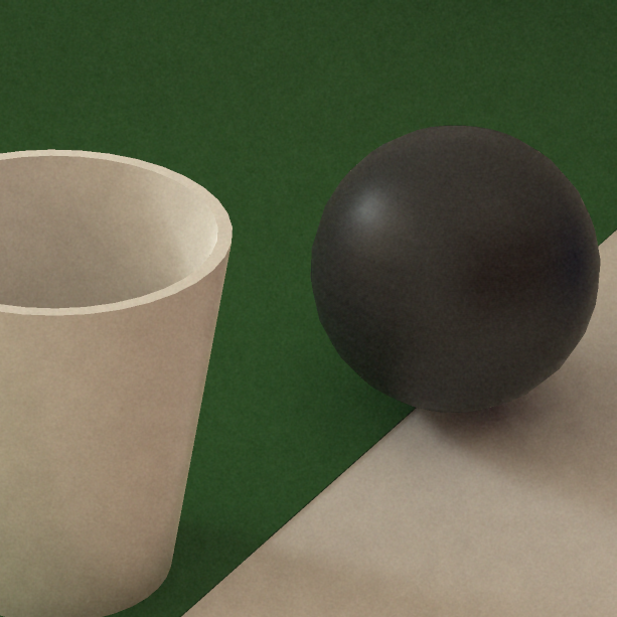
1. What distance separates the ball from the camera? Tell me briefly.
The distance between the lens and the ball is 77.6cm.
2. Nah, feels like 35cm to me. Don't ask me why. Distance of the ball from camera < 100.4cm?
yes
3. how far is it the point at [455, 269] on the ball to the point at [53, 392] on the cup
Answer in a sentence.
The 3D distance between the point at [455, 269] on the ball and the point at [53, 392] on the cup comes to 11.9cm.
